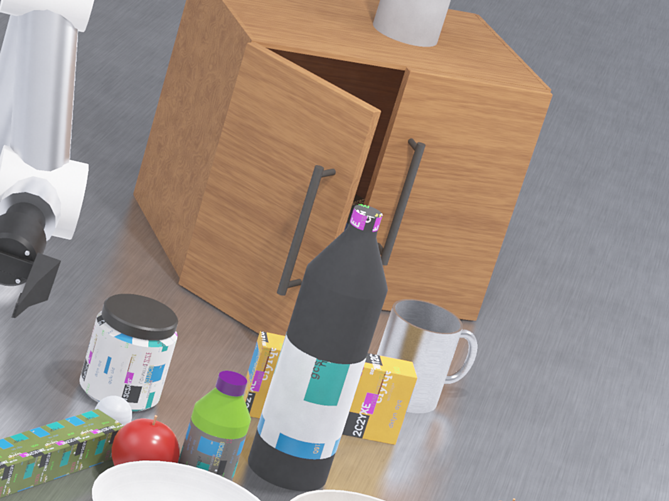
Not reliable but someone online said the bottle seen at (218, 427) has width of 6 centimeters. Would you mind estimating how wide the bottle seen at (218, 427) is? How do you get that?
Depth ≈ 247.4 cm
Opposite edges: (192, 414), (247, 430)
Span in pixels = √((247 - 192)² + (430 - 414)²) = 57 px
Focal length ≈ 2440 px
True span = depth × span in pixels / focal length = 247.4 × 57 / 2440 = 5.8 cm
